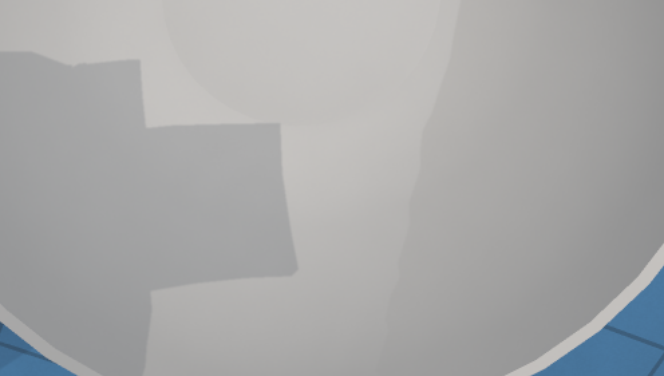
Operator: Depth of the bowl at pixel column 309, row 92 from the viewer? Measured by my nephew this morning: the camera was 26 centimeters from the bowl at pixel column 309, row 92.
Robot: 26 centimeters
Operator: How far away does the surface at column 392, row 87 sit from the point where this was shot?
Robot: around 26 centimeters
